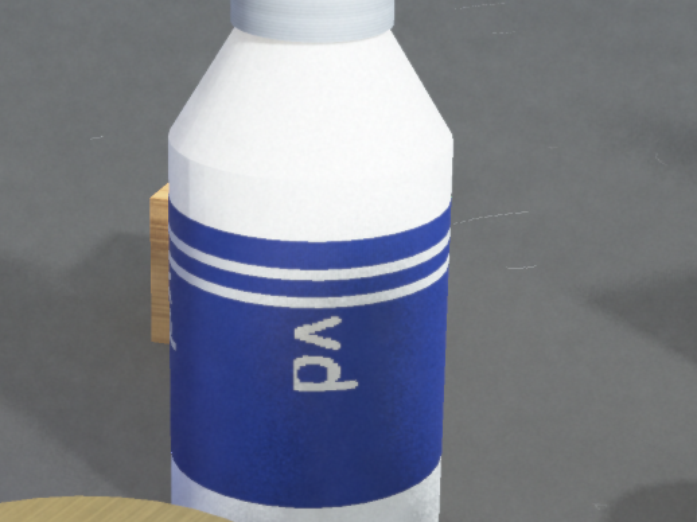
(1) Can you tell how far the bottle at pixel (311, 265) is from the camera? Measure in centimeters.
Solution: 39.8 centimetres.
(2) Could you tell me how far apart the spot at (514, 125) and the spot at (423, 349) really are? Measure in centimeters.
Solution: 29 centimetres.
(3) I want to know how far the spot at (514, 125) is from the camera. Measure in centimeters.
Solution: 69.7 centimetres.
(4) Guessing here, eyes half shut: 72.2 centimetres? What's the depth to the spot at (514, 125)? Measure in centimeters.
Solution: 69.7 centimetres.
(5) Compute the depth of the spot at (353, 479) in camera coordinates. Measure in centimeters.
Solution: 41.5 centimetres.
